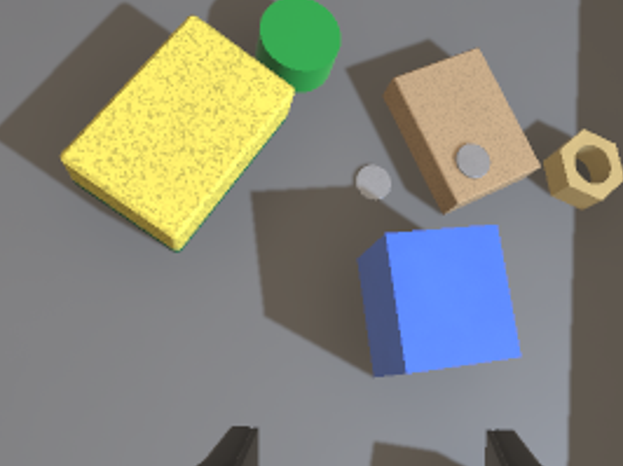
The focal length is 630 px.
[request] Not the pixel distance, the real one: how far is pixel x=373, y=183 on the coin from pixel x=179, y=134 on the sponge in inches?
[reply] roughly 4.3 inches
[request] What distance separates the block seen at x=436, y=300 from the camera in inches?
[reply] roughly 11.3 inches
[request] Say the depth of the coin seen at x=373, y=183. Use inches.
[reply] roughly 14 inches
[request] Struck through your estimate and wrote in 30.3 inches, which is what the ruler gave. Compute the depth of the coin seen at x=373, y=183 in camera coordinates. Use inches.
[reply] 30.3 inches
